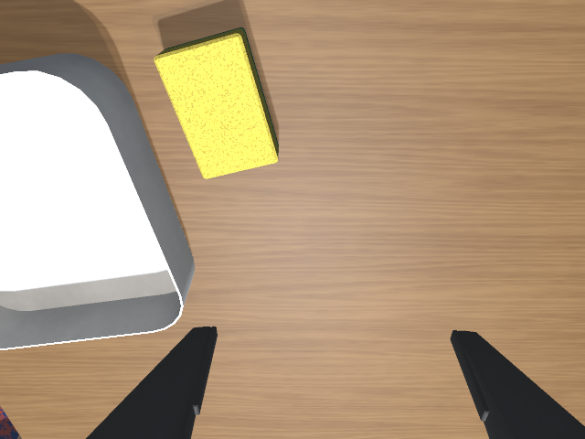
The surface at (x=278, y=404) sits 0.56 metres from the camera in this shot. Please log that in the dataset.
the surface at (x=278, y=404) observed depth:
0.56 metres
